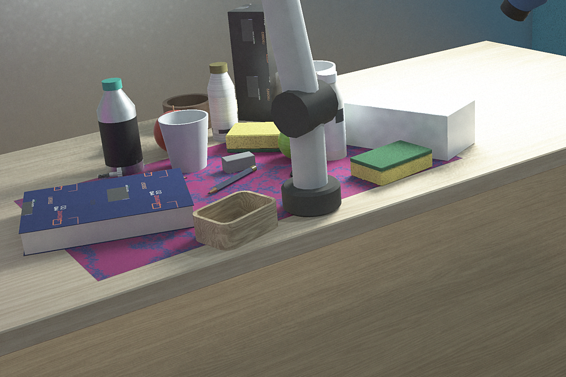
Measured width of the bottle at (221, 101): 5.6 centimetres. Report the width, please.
5.6 centimetres
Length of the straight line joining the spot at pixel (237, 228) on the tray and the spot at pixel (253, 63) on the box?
65.6 centimetres
